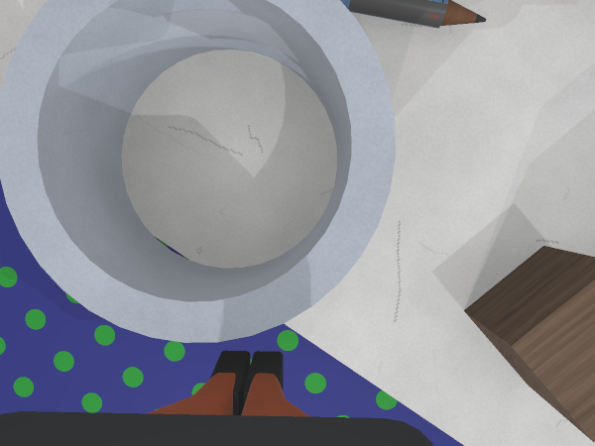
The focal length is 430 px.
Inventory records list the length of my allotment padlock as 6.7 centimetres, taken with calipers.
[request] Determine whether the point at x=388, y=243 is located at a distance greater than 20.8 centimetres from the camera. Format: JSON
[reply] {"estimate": false}
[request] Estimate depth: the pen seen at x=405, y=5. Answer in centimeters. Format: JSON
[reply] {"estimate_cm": 13.7}
